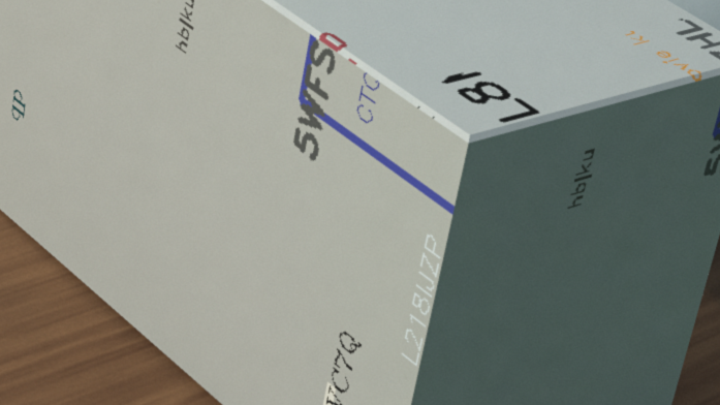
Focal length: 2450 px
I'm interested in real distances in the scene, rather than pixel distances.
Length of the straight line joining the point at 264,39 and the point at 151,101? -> About 3.6 cm, straight-line.
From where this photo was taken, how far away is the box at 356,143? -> Looks like 38.4 cm.
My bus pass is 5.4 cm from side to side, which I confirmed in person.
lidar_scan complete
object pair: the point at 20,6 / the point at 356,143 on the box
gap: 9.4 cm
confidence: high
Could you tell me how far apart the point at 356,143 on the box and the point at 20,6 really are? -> Straight line: 9.4 cm.
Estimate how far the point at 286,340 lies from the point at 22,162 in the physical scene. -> I get 7.9 cm.
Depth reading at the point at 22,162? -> The depth is 45.9 cm.
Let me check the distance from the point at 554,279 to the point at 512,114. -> Straight line: 3.6 cm.
